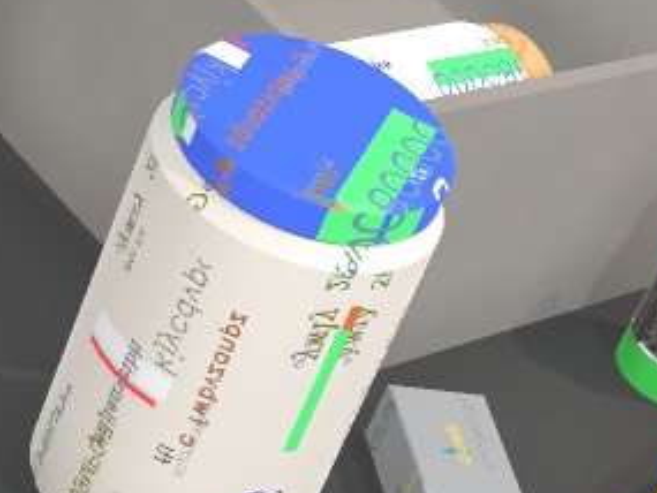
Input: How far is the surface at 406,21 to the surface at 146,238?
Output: 15.4 inches
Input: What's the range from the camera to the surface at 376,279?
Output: 27.7 inches
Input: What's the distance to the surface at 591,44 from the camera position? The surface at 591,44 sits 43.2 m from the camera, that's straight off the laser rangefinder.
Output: About 43.2 inches, going by the photo. Is 43.2 m a typo?
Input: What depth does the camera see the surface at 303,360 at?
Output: 28.1 inches
